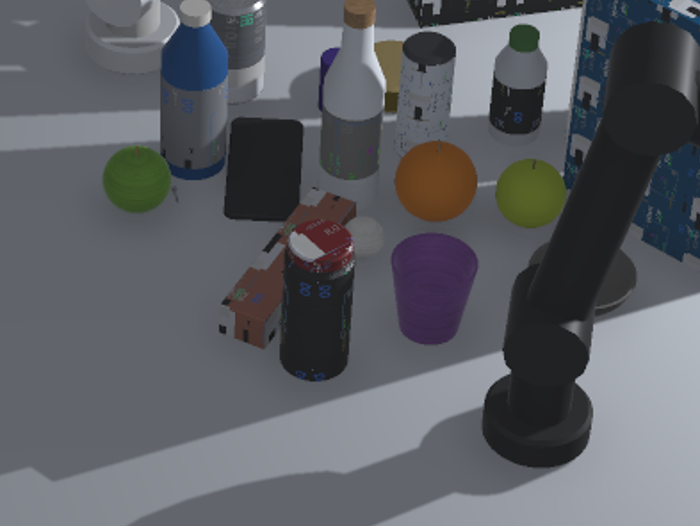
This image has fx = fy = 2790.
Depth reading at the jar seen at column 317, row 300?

2.51 metres.

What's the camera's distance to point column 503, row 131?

2.85 metres.

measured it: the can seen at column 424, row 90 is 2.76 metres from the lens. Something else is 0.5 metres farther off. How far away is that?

3.26 metres.

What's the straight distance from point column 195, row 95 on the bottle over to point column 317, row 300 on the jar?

0.31 metres.

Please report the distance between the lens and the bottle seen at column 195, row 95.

2.72 metres.

